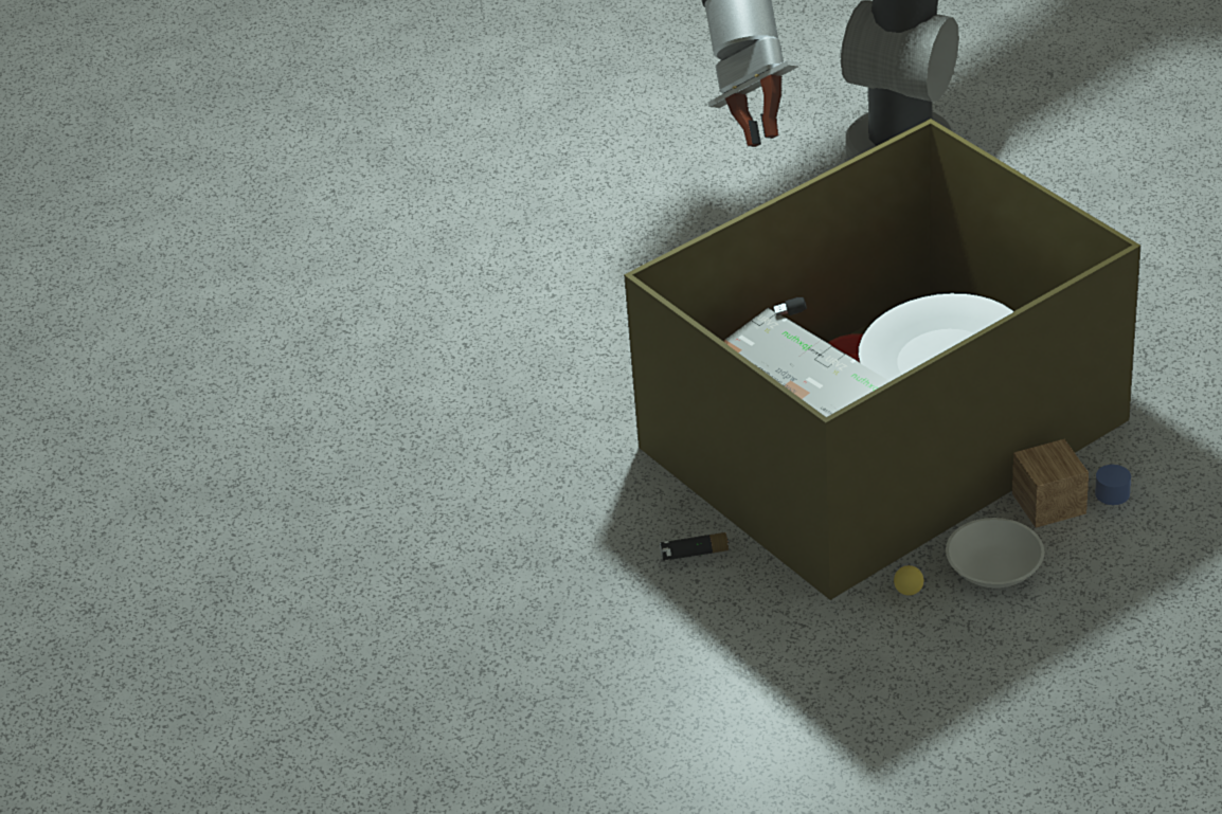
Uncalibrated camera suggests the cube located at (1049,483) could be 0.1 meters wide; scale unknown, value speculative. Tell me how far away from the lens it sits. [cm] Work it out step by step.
Actual span ≈ 8.0 cm
Endpoints: (1012, 493), (1088, 472)
Span in the image = √((1088 - 1012)² + (493 - 472)²) = 79 px
Focal length ≈ 2690 px
Depth = focal length · actual span / span in the image = 2690 · 8.0 / 79 = 272.4 cm
